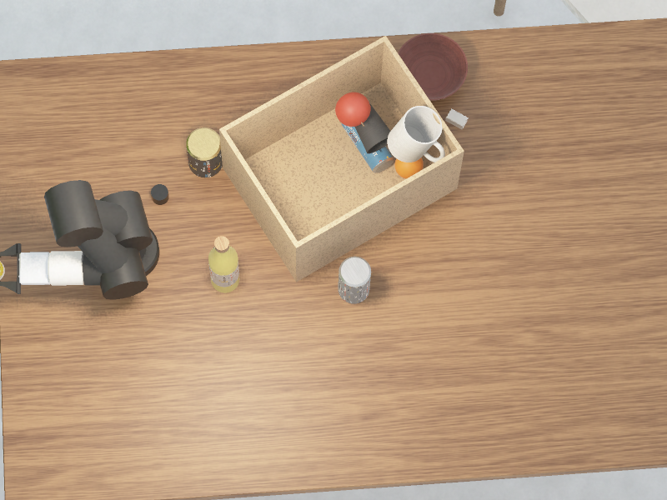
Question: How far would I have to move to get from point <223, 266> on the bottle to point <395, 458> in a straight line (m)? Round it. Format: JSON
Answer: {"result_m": 0.5}

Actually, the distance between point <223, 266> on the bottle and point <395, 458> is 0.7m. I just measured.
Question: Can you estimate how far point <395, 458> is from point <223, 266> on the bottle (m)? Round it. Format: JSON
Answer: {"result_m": 0.7}

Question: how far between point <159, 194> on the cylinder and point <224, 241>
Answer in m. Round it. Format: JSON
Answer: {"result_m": 0.4}

